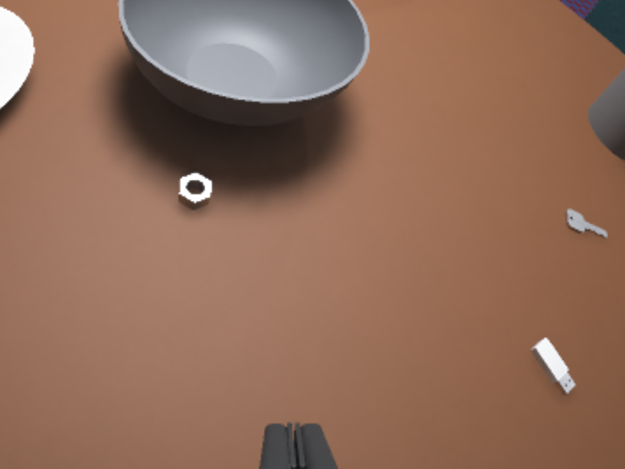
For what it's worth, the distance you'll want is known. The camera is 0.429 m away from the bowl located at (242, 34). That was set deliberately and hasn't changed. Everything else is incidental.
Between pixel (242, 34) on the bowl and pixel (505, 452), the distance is 0.368 m.
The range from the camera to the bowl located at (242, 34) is 0.429 m.
